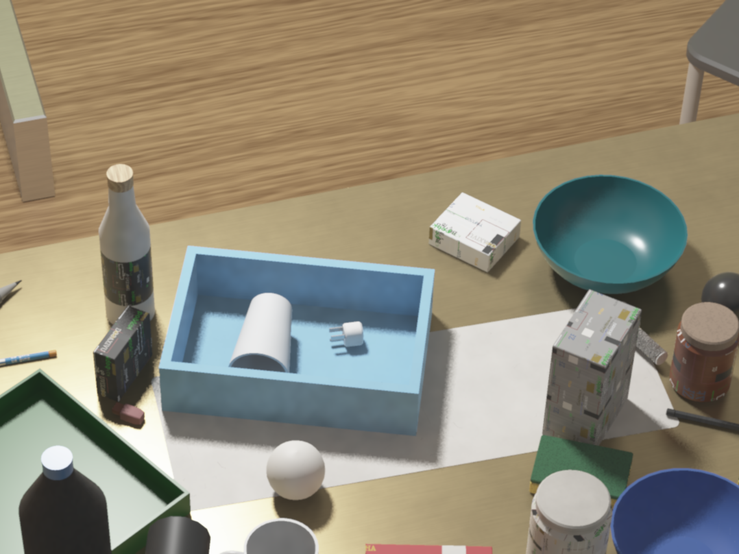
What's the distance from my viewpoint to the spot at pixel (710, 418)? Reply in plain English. Estimated at 2.7 m.
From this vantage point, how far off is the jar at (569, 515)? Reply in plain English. It's roughly 2.4 m from the lens.
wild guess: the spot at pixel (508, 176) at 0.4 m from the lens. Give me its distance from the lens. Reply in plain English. Somewhere near 3 m.
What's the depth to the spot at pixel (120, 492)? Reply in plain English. I'd say 2.6 m.
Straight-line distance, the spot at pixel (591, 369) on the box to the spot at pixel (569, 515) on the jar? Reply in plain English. Roughly 0.2 m in a straight line.
